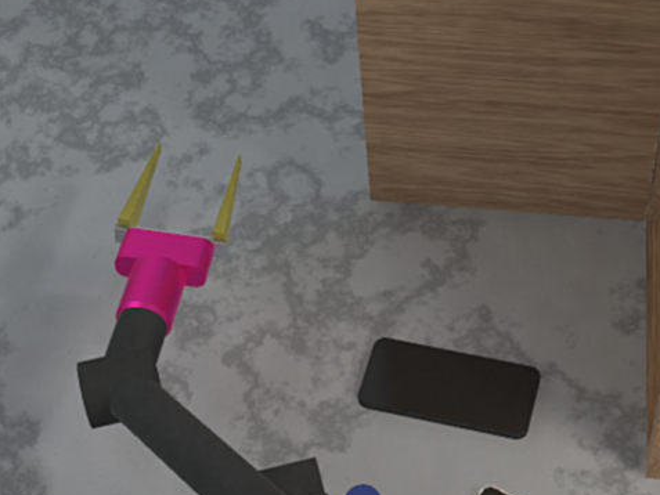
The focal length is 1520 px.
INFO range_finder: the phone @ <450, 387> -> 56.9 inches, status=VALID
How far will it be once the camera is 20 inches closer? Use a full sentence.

It works out to 36.9 inches.

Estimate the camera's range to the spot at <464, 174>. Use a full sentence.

The z-distance from the camera to the spot at <464, 174> is 60.5 inches.

